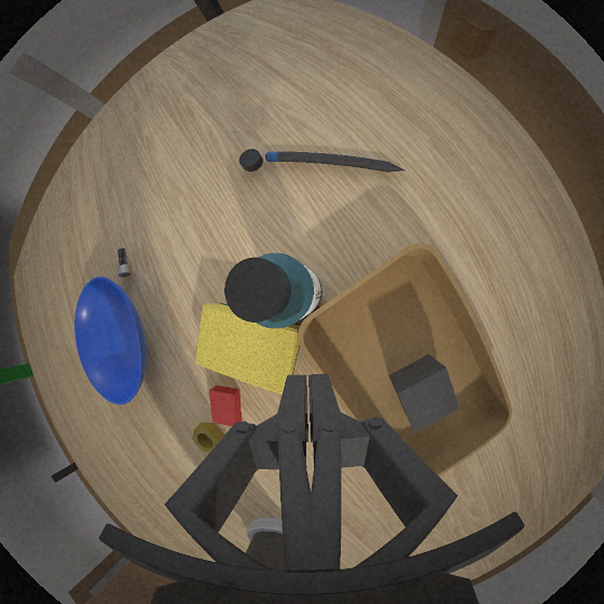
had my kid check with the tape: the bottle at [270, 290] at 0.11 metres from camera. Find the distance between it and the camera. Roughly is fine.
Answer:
0.11 metres
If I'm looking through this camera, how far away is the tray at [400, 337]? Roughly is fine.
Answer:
0.2 metres
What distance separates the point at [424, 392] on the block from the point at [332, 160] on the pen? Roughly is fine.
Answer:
0.22 metres
